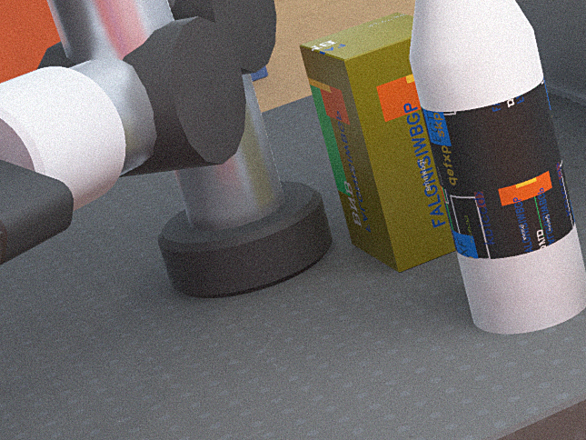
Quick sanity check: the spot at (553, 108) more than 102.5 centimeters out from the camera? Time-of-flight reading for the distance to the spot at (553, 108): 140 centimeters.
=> yep
